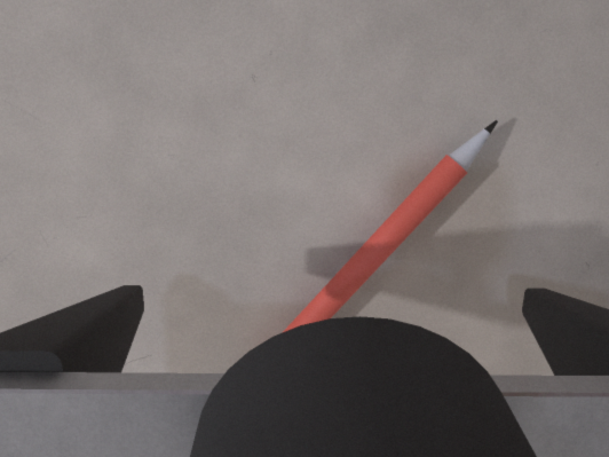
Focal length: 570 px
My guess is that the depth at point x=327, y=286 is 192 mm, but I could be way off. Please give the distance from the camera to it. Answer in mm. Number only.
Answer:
187
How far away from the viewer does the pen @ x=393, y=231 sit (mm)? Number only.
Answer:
179
